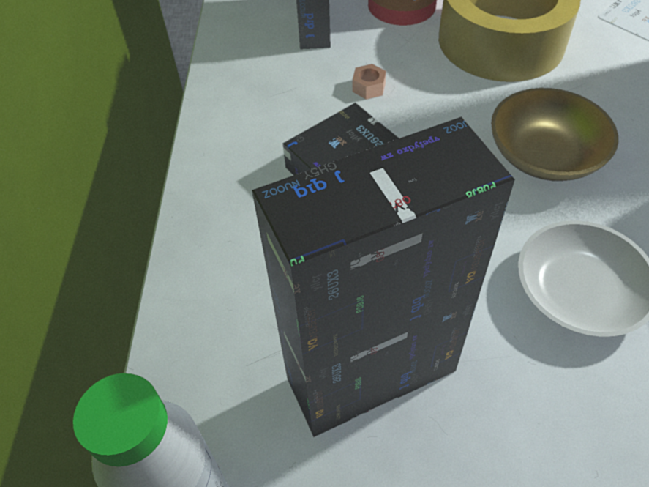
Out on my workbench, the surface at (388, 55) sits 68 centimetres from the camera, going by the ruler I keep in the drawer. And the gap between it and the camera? 68 centimetres.
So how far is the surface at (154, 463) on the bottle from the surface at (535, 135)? 45.7 centimetres.
